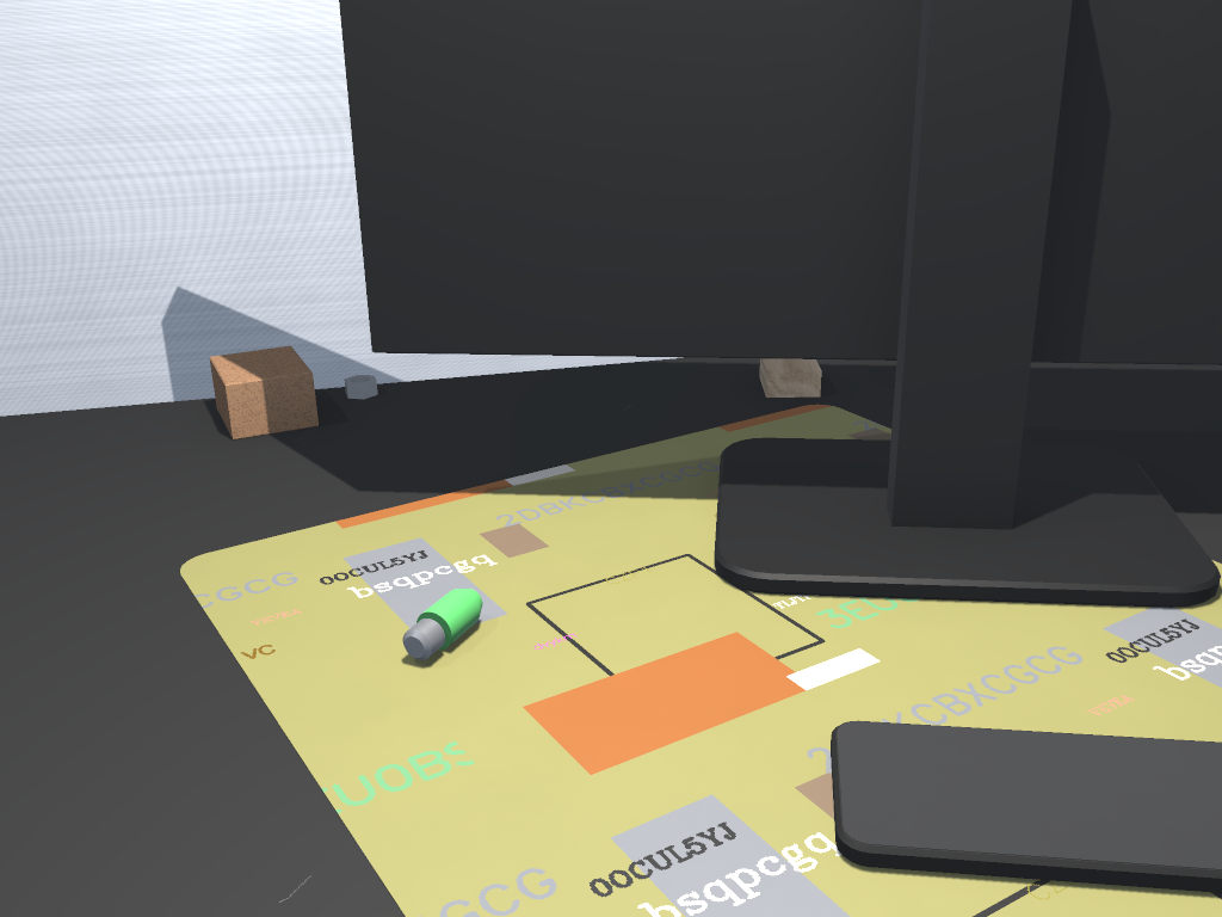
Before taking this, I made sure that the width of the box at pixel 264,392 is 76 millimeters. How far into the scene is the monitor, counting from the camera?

around 732 millimeters

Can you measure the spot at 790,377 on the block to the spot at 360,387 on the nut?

around 360 millimeters

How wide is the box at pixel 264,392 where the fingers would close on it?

76 millimeters

